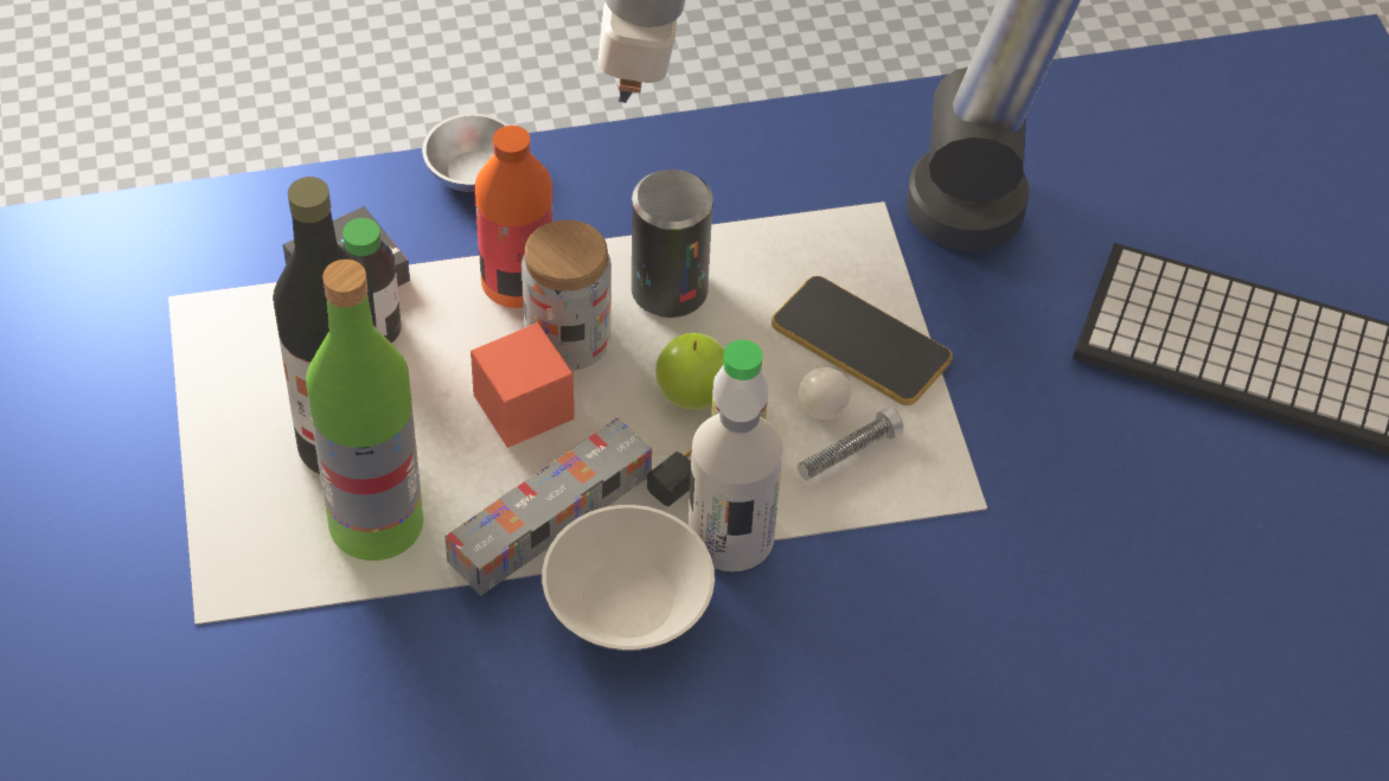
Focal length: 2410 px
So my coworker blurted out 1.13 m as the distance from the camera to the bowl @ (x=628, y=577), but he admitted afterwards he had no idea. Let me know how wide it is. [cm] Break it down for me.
Depth ≈ 185.3 cm
Edge pixels: (543, 577), (714, 577)
Span in the image = 714 - 543 = 171 px
Actual span = depth × span in the image / focal length = 185.3 × 171 / 2410 = 13.1 cm
